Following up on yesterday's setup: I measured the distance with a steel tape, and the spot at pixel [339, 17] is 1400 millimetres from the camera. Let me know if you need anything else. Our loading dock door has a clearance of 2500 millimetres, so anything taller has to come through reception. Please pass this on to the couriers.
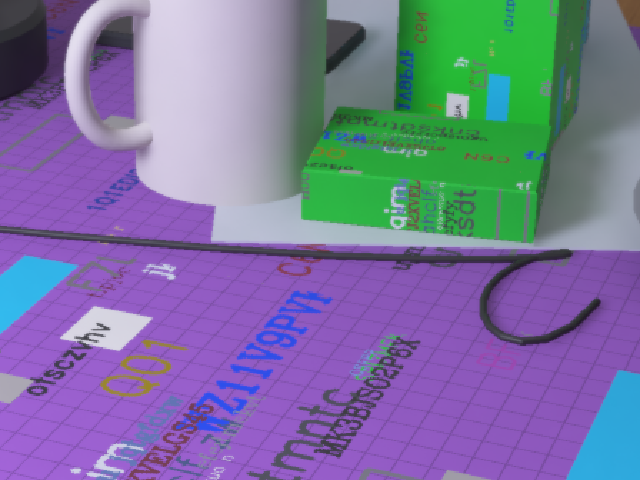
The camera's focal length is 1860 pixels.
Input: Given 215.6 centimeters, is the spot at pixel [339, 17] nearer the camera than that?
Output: yes
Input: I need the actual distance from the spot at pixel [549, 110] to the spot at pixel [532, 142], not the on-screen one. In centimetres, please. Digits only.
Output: 4.6
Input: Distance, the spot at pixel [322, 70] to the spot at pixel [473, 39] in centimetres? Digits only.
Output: 10.5
